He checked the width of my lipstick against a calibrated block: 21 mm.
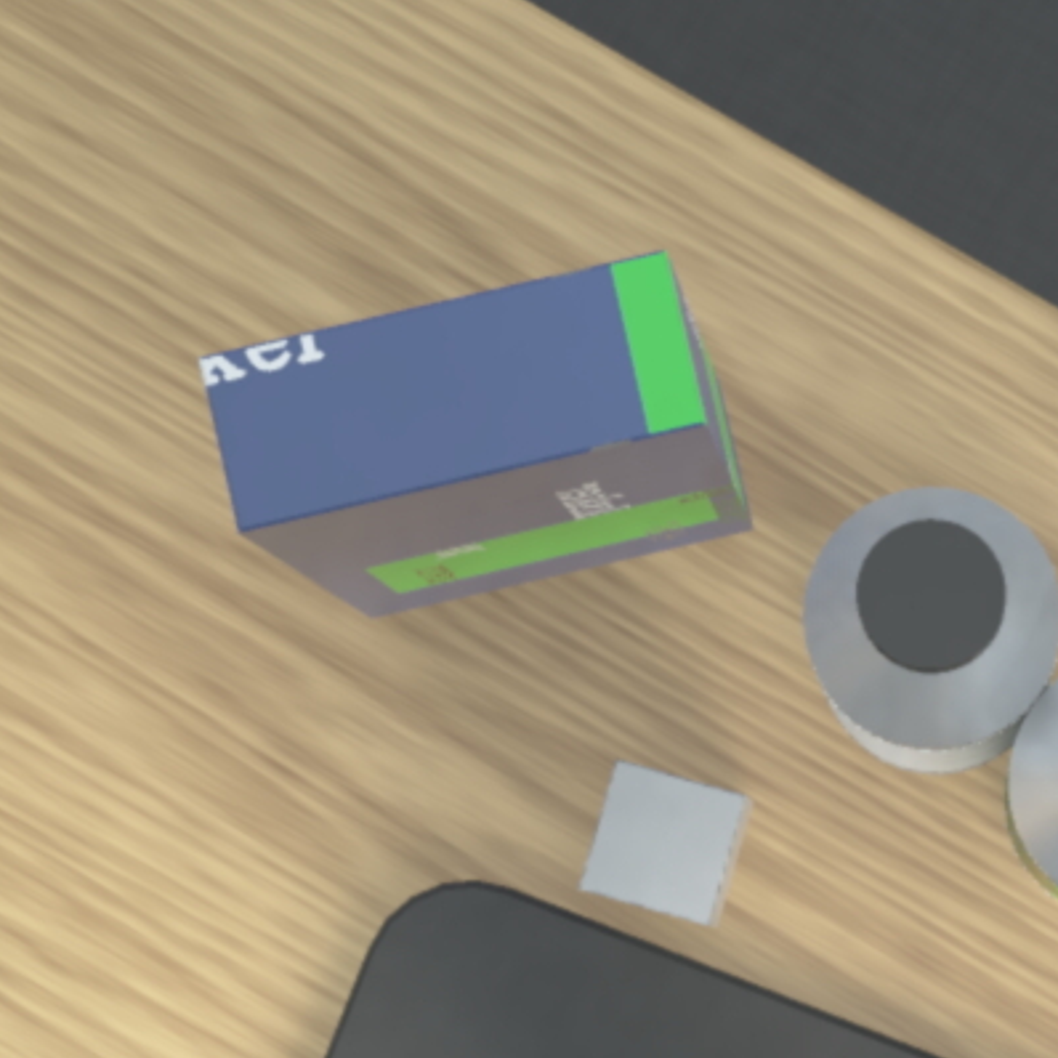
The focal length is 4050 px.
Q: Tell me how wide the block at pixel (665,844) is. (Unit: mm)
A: 32 mm
